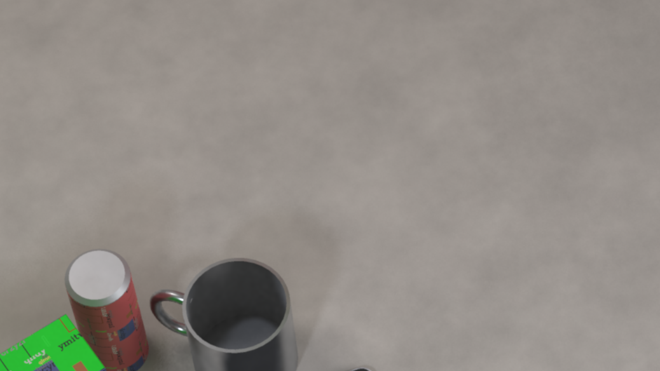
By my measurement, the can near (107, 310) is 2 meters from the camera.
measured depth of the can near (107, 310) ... 2 meters.
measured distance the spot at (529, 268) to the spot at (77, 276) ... 0.4 meters.
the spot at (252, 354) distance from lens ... 2 meters.
